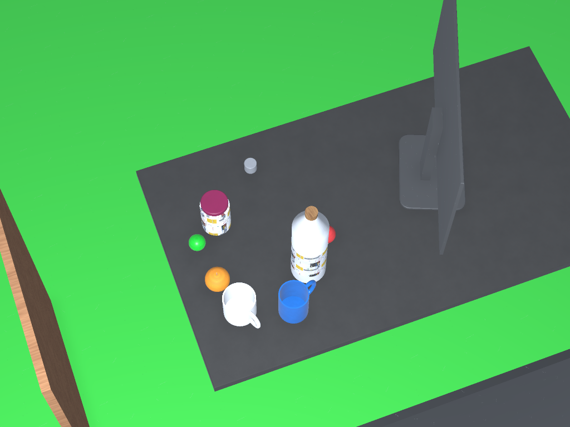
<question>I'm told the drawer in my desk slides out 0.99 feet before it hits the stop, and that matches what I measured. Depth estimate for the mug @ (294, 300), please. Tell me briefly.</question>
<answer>About 9.6 feet from the camera.</answer>
